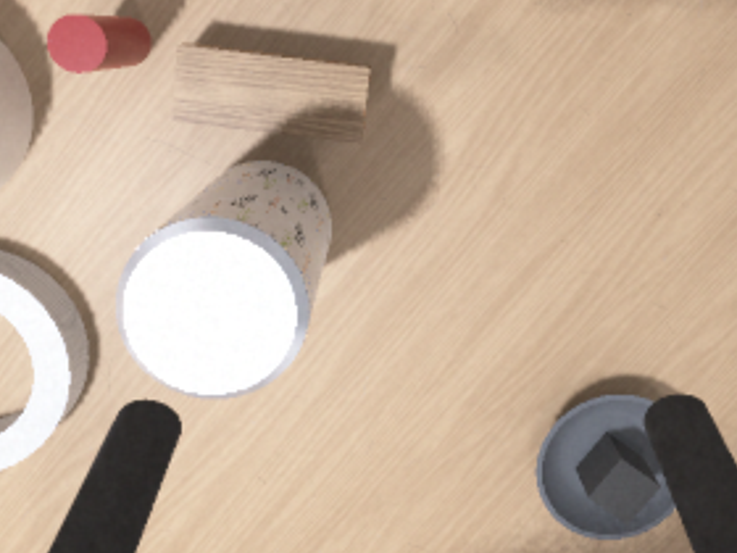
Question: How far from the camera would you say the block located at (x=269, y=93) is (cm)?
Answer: approximately 33.3 centimetres

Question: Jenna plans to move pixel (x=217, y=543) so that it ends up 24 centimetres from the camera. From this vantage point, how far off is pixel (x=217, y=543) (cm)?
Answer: approximately 43.9 centimetres

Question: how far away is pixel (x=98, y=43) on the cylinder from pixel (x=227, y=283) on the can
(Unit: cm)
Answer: approximately 11.7 centimetres

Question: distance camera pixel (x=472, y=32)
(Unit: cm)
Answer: approximately 34.9 centimetres

